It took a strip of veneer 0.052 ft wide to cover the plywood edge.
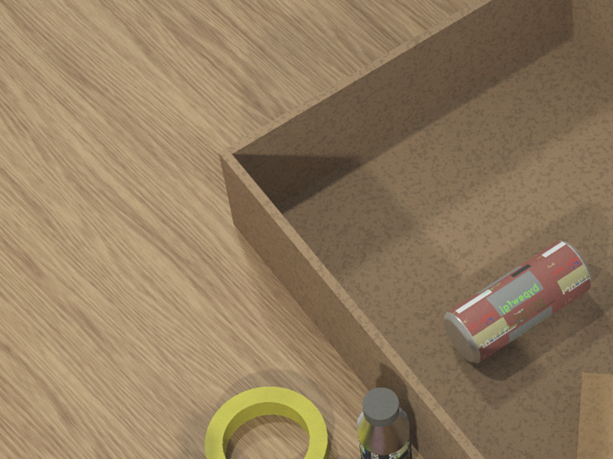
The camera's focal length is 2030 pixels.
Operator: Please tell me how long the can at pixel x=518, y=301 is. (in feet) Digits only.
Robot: 0.5
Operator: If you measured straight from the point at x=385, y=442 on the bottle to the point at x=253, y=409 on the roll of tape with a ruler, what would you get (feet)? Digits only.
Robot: 0.5
